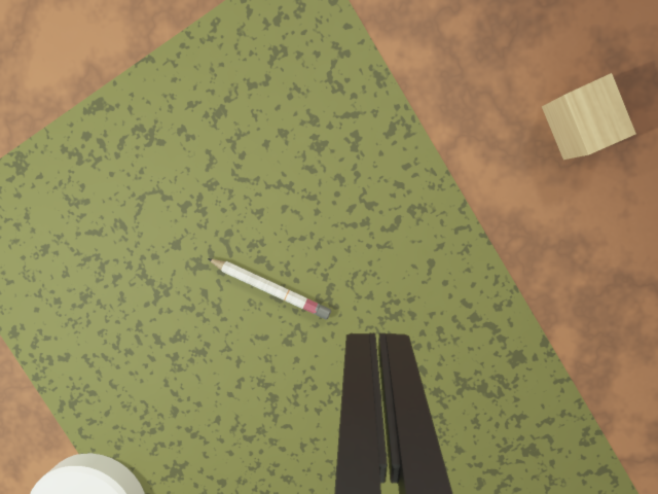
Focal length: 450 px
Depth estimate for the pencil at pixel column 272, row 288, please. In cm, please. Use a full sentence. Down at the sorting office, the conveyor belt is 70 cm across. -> Seen from the camera, the pencil at pixel column 272, row 288 lies at a depth of 32.7 cm.
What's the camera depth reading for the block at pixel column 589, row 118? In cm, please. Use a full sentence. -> Relative to the camera, the block at pixel column 589, row 118 sits at a depth of 27.4 cm.
